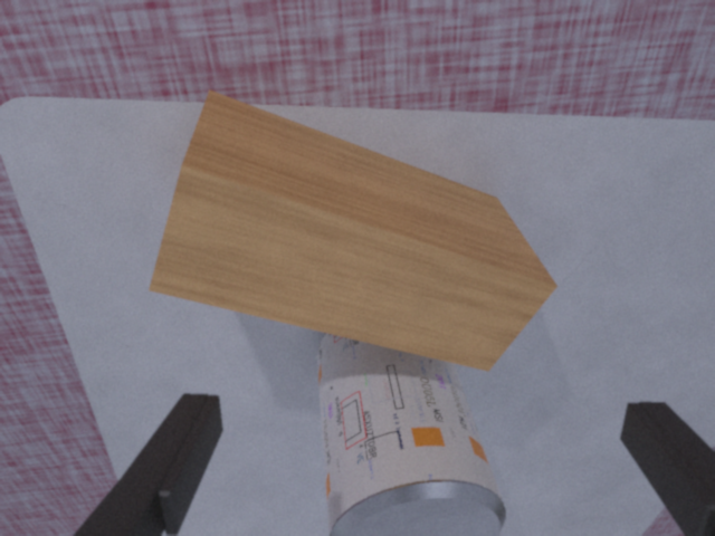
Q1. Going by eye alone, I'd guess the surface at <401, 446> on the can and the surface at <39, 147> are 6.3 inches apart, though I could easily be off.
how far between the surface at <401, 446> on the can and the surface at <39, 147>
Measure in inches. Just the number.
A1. 7.4

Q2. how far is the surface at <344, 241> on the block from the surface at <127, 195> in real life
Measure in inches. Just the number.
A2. 4.4

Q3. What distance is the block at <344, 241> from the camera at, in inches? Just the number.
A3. 6.6

